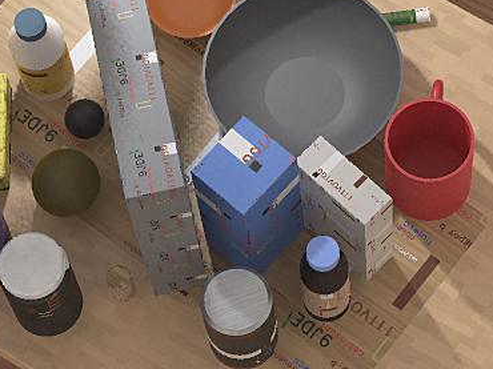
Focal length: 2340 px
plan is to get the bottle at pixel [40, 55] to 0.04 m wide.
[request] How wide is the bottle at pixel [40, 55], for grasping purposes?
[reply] 0.05 m.
